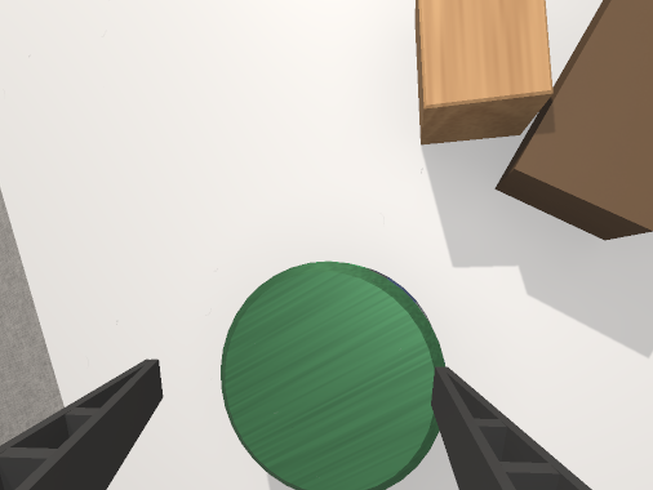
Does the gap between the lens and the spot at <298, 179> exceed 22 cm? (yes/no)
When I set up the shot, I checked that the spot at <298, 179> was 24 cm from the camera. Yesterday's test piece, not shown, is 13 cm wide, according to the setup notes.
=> yes
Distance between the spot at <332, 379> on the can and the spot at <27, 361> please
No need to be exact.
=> approx. 224 cm
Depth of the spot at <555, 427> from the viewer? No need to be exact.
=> approx. 20 cm
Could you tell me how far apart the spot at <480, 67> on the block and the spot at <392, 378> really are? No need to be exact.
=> approx. 15 cm
